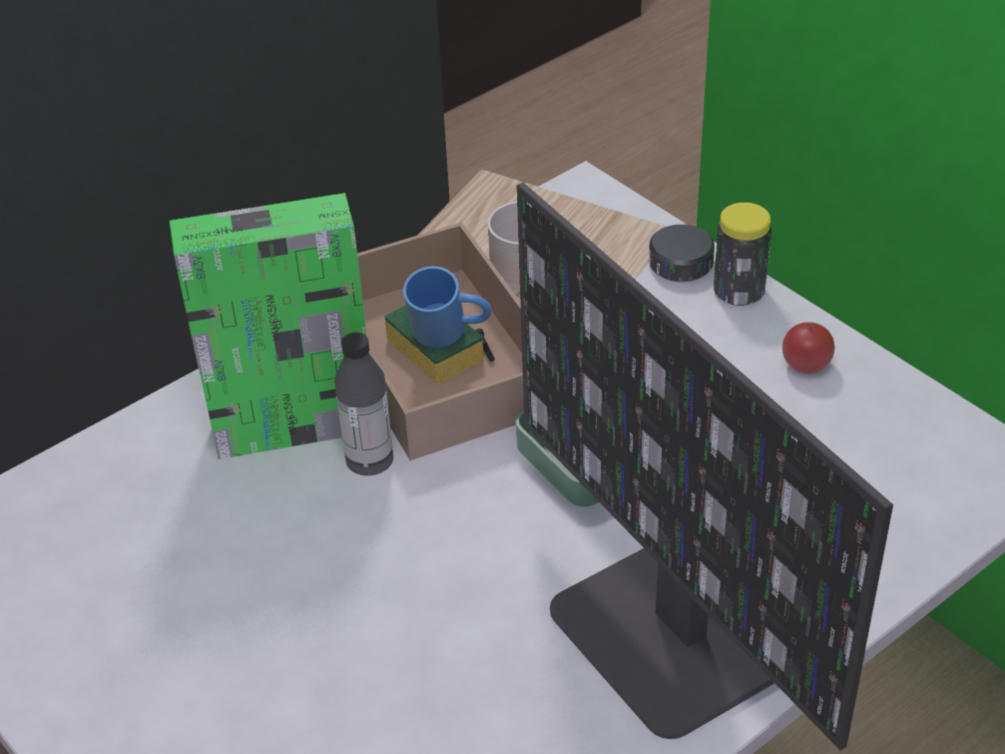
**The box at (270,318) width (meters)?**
0.19 meters

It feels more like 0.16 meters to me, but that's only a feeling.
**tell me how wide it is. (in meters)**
0.19 meters

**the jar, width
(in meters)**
0.07 meters

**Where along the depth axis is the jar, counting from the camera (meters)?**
2.05 meters

